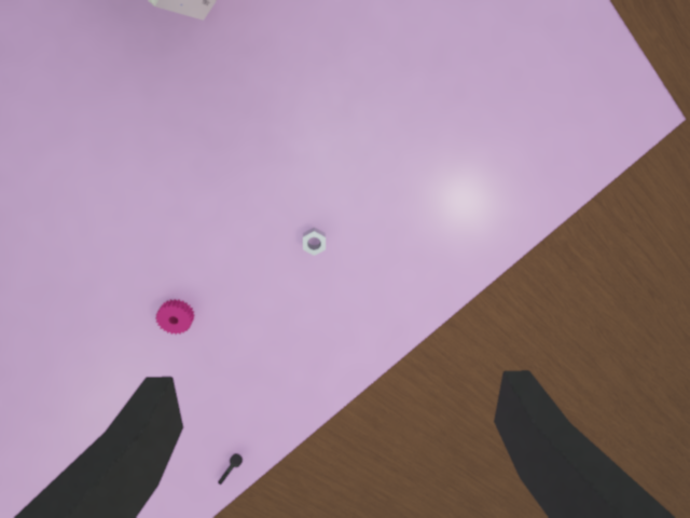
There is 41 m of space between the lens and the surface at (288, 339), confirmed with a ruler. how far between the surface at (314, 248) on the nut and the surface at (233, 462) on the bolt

Around 27.2 cm.

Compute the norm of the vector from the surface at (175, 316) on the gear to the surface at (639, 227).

Around 151.4 cm.

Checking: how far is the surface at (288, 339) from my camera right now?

Roughly 40.9 cm. The 41 m figure must have the wrong number or unit.

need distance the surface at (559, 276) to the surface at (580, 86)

Around 127.1 cm.

